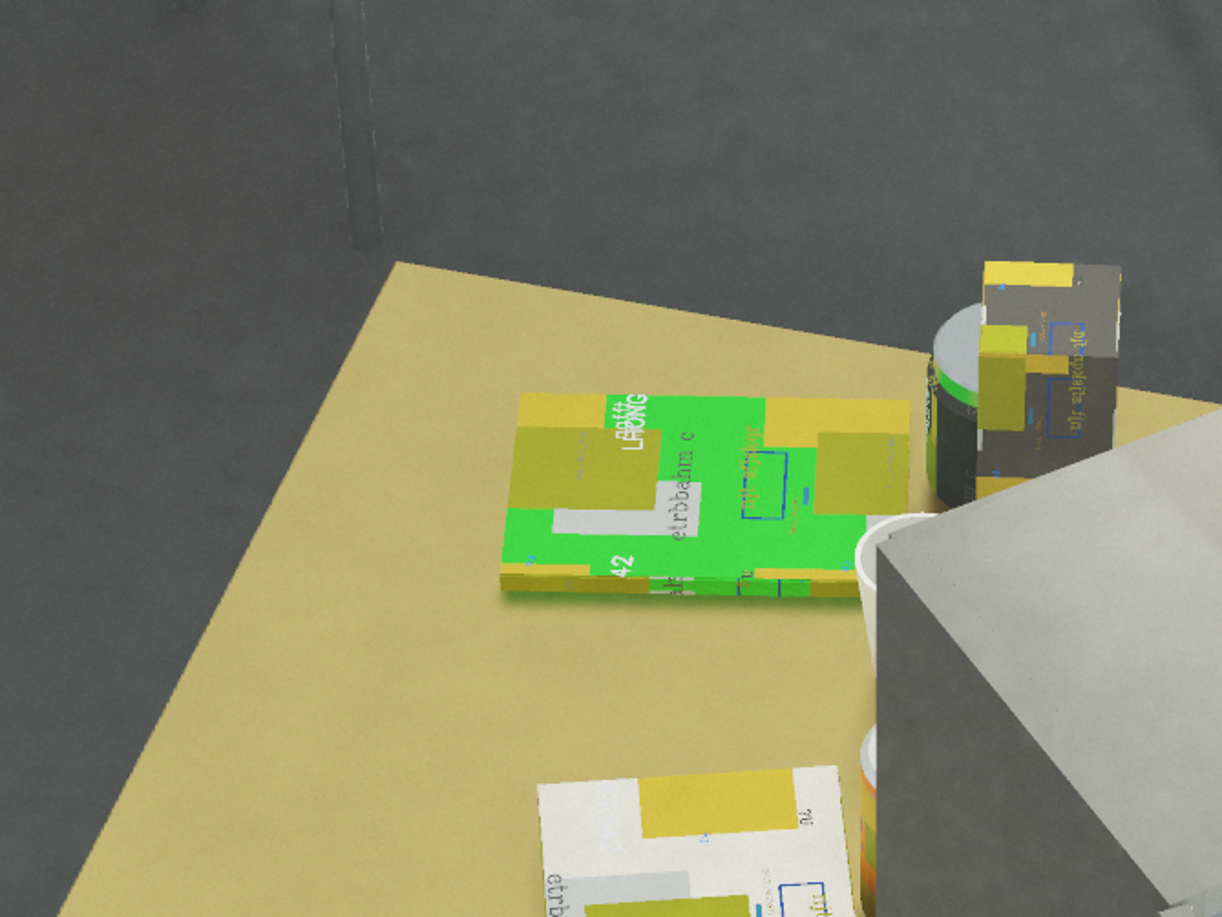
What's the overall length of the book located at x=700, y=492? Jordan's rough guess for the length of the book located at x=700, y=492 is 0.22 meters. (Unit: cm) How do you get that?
Depth ≈ 288.7 cm
Edge pixels: (509, 491), (906, 499)
Size in pixels = √((906 − 509)² + (499 − 491)²) = 397 px
Focal length ≈ 5270 px
Physical size = depth × size in pixels ÷ focal length = 288.7 × 397 ÷ 5270 = 21.7 cm
